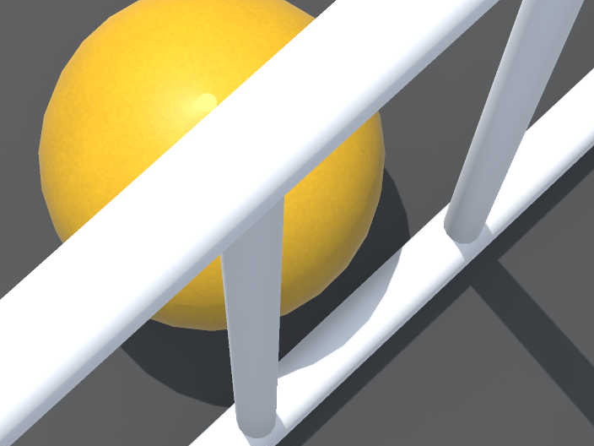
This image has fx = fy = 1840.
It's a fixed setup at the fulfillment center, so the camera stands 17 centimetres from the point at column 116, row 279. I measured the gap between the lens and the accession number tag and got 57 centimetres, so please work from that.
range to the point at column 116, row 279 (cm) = 17
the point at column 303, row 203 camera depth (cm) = 30
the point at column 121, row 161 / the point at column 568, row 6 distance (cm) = 10
